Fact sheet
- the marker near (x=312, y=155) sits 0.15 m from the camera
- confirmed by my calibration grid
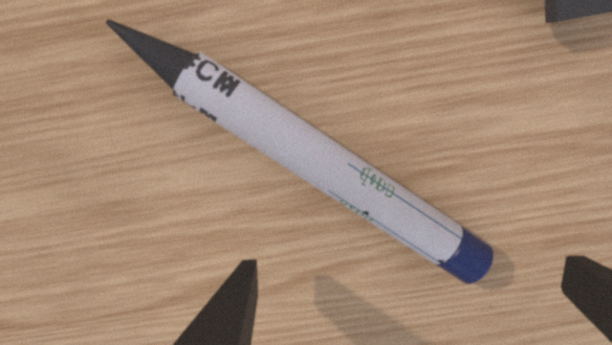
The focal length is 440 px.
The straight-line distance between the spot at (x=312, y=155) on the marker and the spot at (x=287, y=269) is 0.06 m.
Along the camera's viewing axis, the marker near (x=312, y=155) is 0.15 m out.
